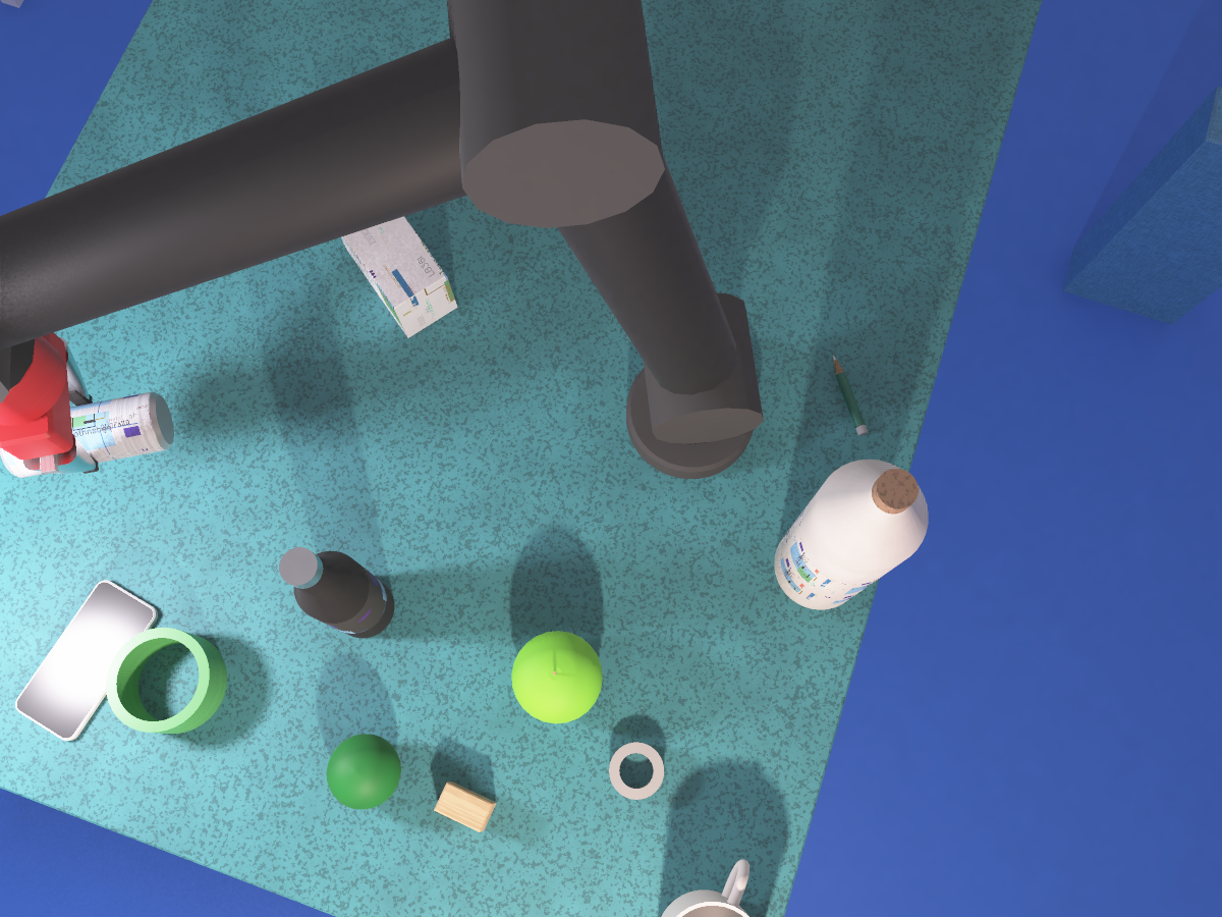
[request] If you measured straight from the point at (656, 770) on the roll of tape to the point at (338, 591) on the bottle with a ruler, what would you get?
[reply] 33.9 cm
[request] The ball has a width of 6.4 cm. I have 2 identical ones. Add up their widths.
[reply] 12.8 cm
